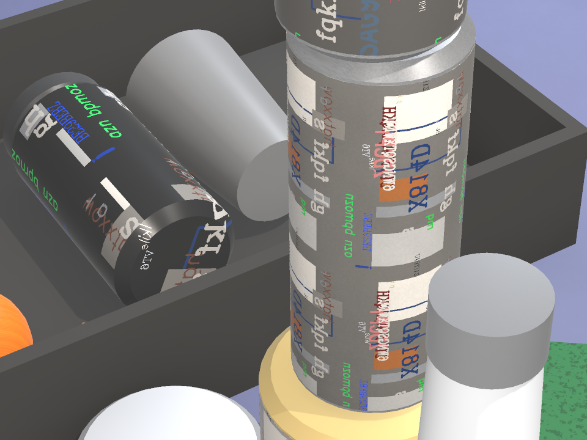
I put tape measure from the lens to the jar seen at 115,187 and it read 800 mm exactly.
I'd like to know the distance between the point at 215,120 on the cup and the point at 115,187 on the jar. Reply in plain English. The point at 215,120 on the cup and the point at 115,187 on the jar are 78 mm apart.
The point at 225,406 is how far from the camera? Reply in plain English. The point at 225,406 has a depth from the camera of 728 mm.
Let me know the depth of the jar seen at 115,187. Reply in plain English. Along the camera's viewing axis, the jar seen at 115,187 is 800 mm out.
